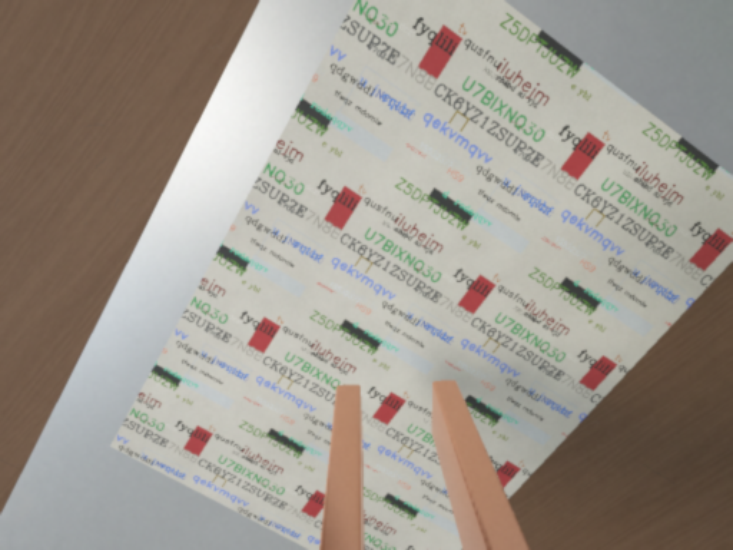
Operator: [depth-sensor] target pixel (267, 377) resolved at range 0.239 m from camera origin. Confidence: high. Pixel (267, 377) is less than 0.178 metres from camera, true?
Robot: No
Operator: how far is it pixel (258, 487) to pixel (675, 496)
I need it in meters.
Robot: I get 0.266 metres.
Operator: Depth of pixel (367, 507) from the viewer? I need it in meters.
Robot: The camera is 0.263 metres from pixel (367, 507).
